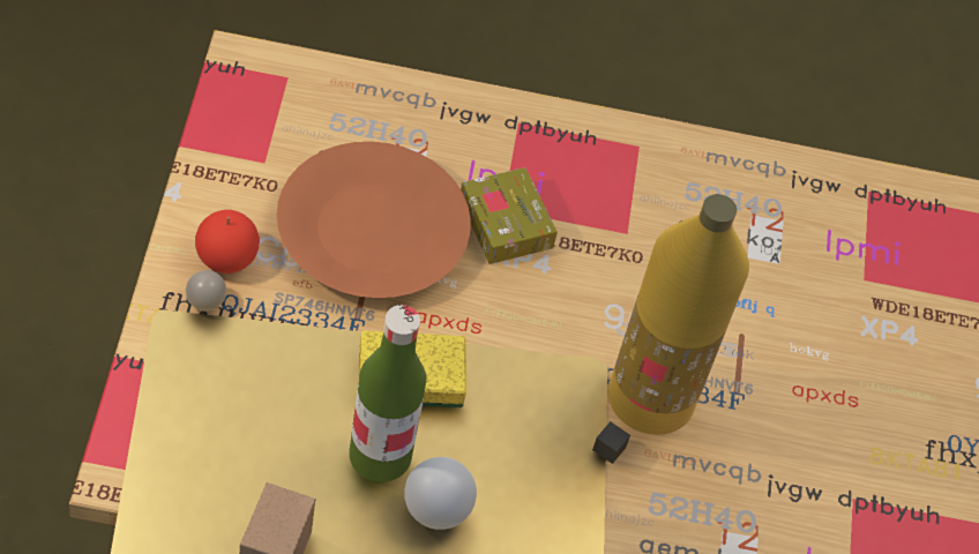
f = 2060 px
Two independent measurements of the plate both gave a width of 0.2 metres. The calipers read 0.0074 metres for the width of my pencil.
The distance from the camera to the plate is 2.16 metres.
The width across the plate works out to 0.2 metres.
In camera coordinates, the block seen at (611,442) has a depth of 2.01 metres.
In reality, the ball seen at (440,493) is 0.07 metres wide.
